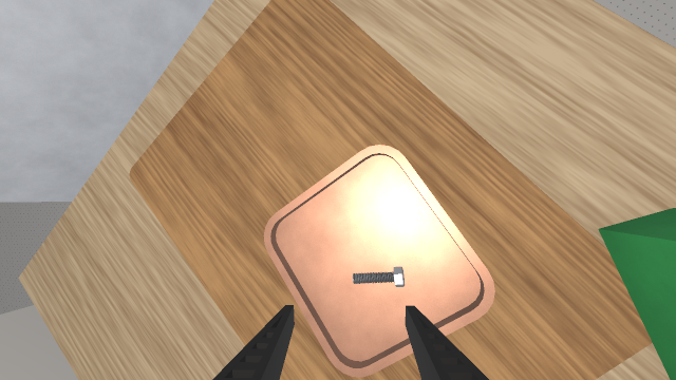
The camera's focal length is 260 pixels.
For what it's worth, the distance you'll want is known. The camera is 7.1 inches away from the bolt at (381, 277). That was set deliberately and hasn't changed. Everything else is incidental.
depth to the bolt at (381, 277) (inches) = 7.1
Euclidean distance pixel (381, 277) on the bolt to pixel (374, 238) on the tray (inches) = 1.1
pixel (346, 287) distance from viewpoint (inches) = 7.7
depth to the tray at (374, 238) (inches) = 7.5
